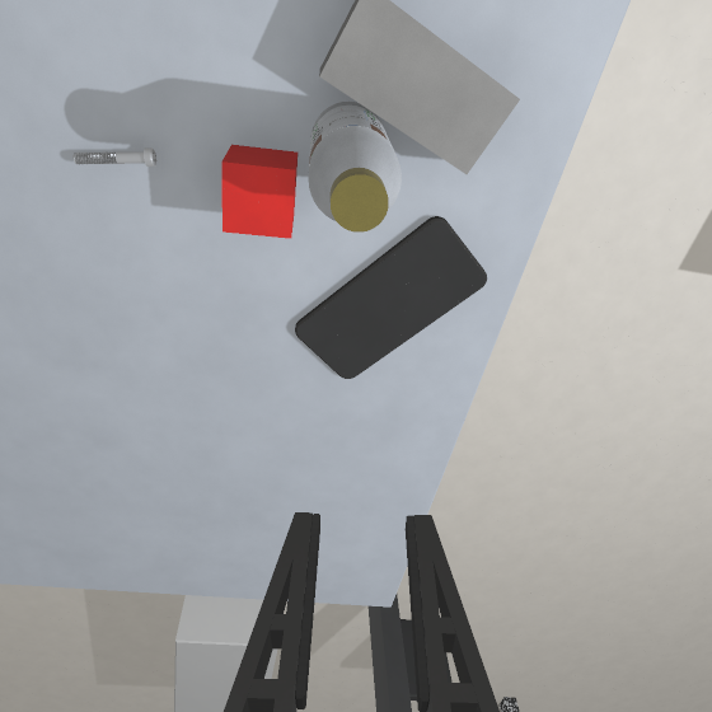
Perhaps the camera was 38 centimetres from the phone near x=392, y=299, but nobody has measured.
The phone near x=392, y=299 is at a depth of 46 centimetres.
